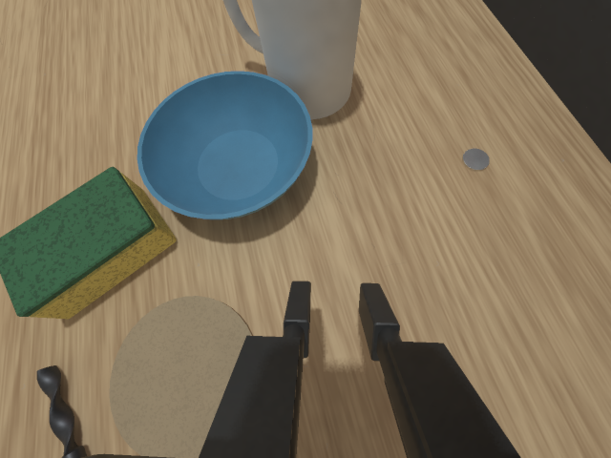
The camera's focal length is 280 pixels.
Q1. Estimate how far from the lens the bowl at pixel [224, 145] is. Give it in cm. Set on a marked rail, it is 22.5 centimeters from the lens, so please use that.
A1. 22.5 centimetres.

